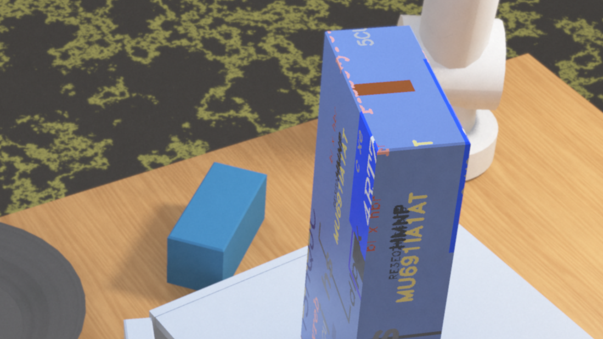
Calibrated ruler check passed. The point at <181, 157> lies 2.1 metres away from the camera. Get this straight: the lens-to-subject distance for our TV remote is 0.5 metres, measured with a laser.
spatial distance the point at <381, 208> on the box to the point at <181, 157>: 1.599 metres
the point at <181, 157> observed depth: 2.1 metres
